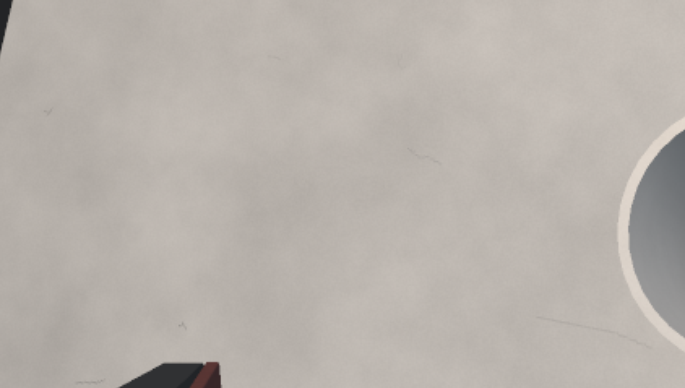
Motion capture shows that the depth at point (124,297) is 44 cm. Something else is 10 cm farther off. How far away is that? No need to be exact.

54 cm.

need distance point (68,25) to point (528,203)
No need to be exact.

22 cm.

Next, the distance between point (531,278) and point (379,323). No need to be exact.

6 cm.

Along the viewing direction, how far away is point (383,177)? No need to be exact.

40 cm.

